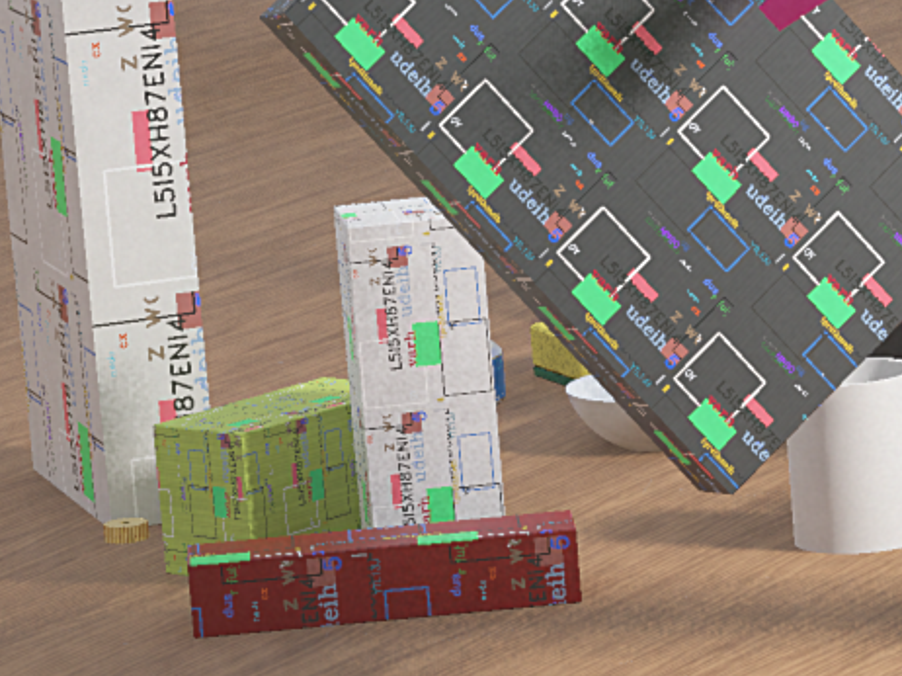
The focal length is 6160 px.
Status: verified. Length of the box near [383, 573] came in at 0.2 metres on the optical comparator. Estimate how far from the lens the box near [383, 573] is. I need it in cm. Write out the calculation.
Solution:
Physical span ≈ 20.0 cm (given)
Edge pixels: (189, 592), (576, 556)
Span in pixels = √((576 − 189)² + (592 − 556)²) = 389 px
Distance = focal length × physical span ÷ span in pixels = 6160 × 20.0 ÷ 389 = 316.7 cm
